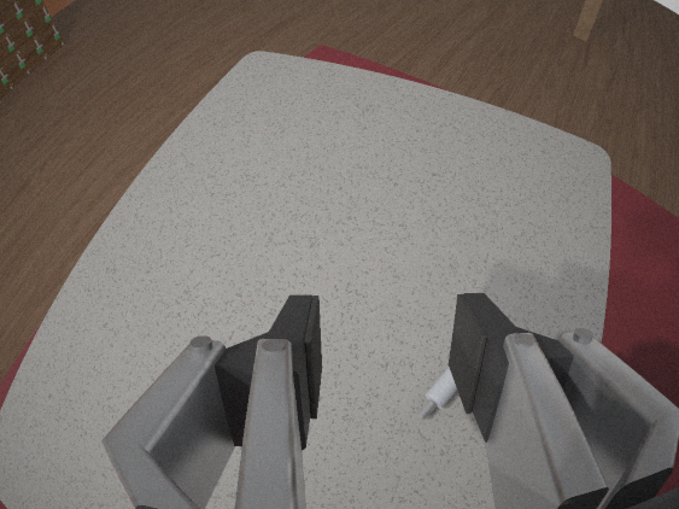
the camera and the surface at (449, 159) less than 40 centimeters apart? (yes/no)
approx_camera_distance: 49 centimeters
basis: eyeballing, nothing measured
Yes.
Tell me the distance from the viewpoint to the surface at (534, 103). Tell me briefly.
The depth of the surface at (534, 103) is 151 centimeters.
